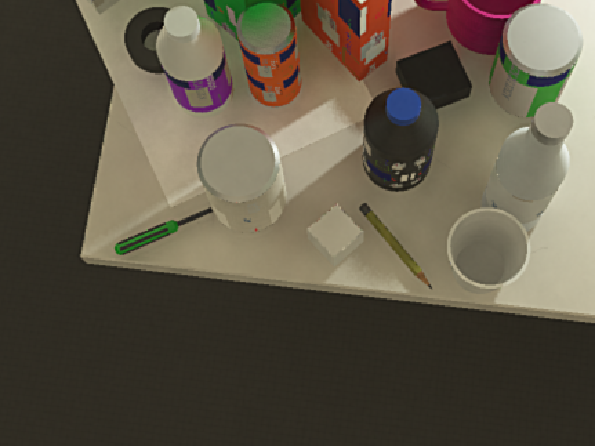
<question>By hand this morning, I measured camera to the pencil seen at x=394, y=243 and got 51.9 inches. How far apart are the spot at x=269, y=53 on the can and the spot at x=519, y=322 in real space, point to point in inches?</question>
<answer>approx. 41.9 inches</answer>
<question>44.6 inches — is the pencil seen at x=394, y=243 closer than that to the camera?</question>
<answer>no</answer>
